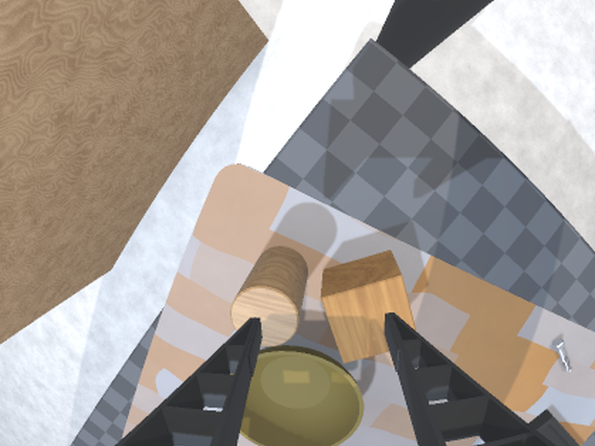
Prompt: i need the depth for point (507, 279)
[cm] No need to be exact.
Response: 24

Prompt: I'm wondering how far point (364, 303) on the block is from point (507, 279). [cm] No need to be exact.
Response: 12

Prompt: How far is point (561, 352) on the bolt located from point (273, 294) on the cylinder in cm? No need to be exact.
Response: 24

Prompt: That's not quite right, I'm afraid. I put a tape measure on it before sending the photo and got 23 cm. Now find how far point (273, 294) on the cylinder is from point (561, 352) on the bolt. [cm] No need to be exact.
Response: 23

